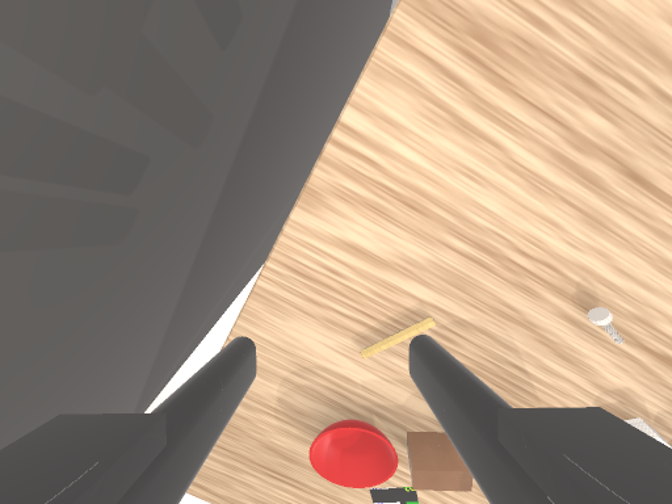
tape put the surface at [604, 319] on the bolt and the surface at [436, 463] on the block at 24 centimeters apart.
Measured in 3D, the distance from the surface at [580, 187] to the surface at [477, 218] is 8.8 centimeters.
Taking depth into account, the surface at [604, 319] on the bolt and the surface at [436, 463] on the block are 24 centimeters apart.
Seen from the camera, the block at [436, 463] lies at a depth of 34.2 centimeters.
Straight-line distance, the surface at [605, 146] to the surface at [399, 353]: 27.4 centimeters.
